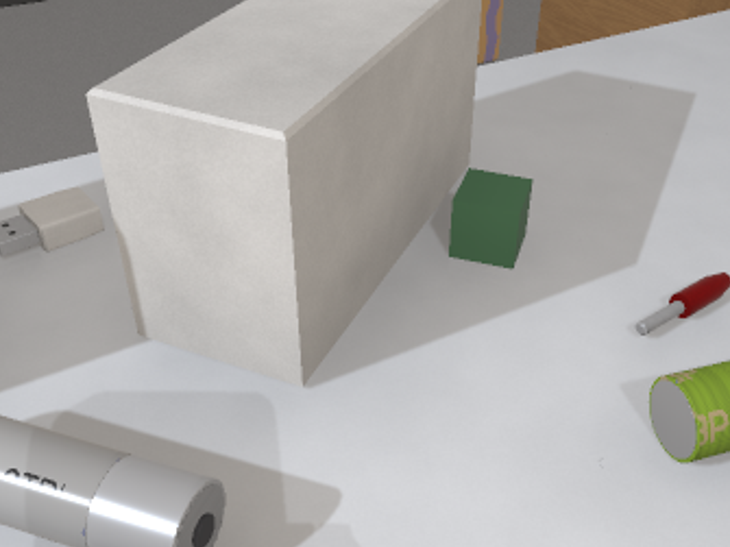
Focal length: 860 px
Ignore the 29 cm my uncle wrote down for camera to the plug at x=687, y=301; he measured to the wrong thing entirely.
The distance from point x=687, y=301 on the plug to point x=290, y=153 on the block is 13 cm.
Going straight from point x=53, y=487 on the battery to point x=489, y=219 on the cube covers 14 cm.
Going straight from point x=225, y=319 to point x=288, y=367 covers 2 cm.
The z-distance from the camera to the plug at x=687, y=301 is 24 cm.
